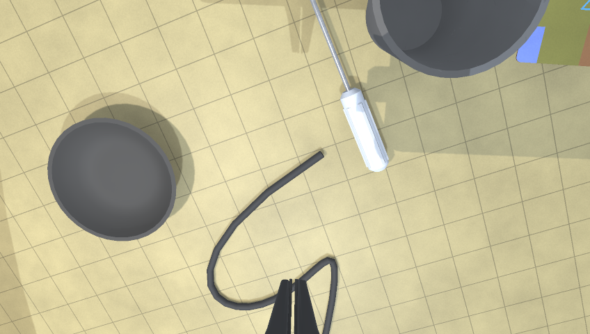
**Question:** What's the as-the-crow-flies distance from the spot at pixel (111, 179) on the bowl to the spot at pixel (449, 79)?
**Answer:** Between the spot at pixel (111, 179) on the bowl and the spot at pixel (449, 79), the distance is 24.9 cm.

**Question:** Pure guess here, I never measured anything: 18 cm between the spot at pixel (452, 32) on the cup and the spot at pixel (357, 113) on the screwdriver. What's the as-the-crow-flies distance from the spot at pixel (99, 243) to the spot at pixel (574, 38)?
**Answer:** Taking depth into account, the spot at pixel (99, 243) and the spot at pixel (574, 38) are 36.6 cm apart.

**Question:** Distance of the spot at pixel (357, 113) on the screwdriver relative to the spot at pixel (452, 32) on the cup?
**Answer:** From the spot at pixel (452, 32) on the cup to the spot at pixel (357, 113) on the screwdriver it is 7 cm.

